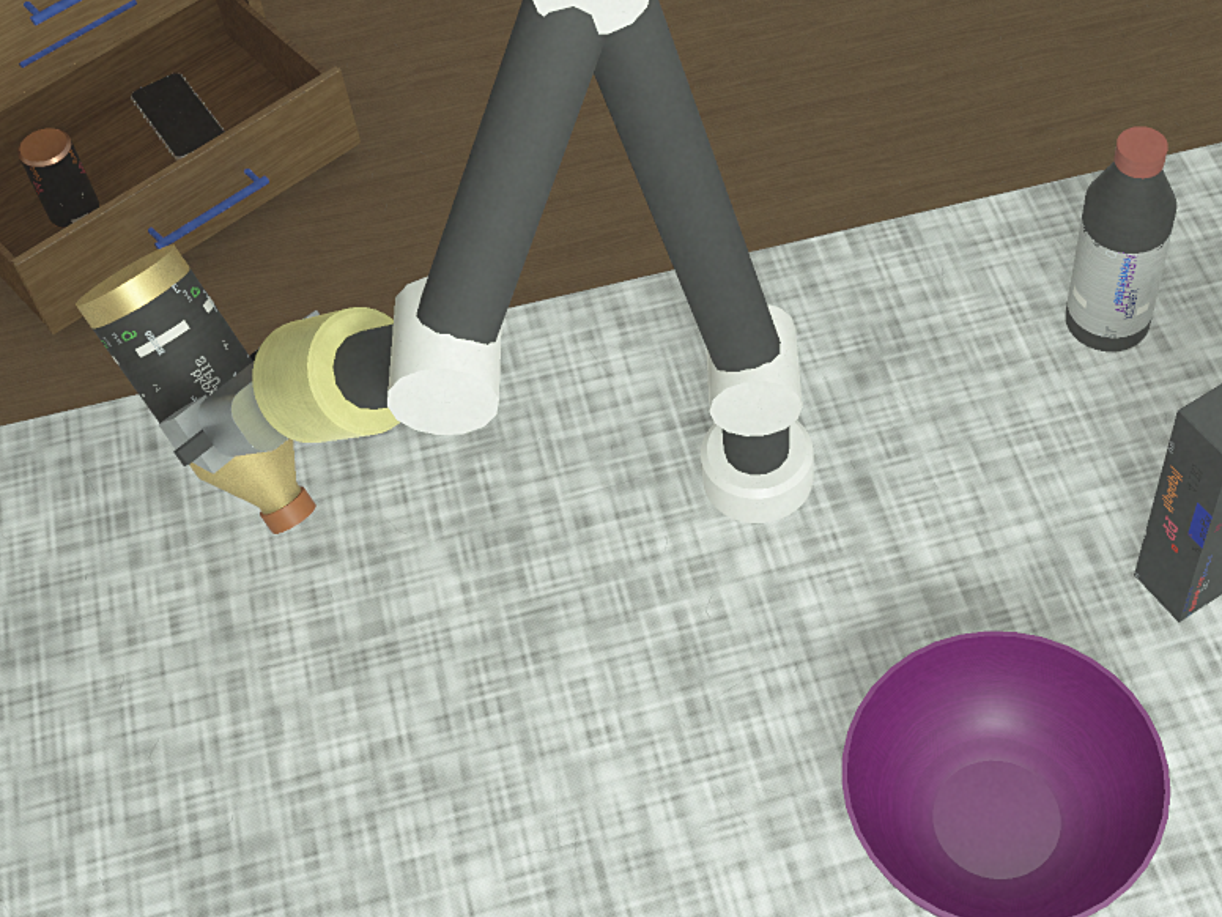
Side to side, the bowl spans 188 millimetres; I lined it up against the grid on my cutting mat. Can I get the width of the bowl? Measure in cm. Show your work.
Real size: about 18.8 cm (your figure)
Answer: 18.8 cm
